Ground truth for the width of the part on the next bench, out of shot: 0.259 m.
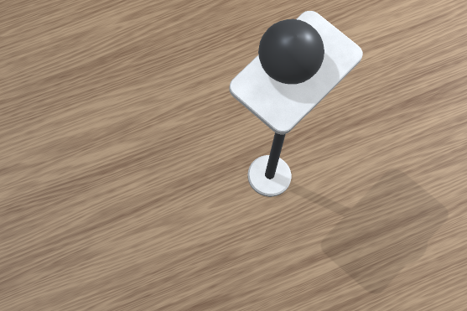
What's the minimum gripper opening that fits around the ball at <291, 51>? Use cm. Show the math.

Depth ≈ 108.5 cm
Edges: (258, 51), (324, 51)
Size in pixels = 324 − 258 = 66 px
Focal length ≈ 1080 px
Real size = depth × size in pixels / focal length = 108.5 × 66 / 1080 = 6.6 cm
